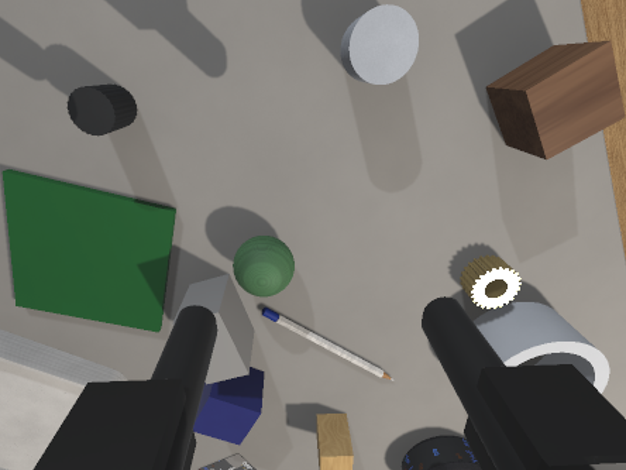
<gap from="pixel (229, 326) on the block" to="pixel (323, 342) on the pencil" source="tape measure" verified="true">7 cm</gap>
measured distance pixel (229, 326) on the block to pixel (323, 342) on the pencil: 7 cm
